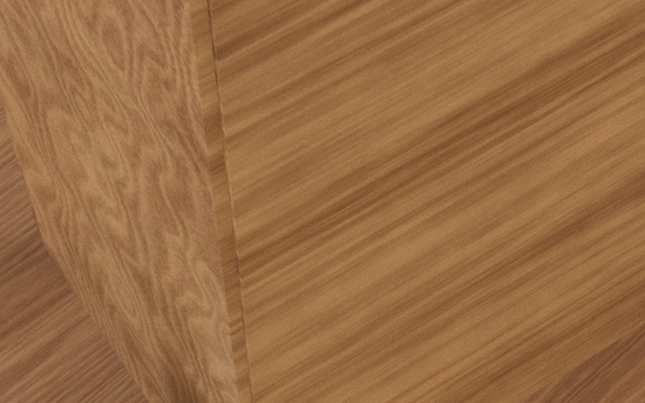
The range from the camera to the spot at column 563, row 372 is 107 cm.
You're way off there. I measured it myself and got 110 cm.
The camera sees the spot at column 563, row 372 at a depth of 110 cm.
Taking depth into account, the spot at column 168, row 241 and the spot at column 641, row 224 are 31 cm apart.
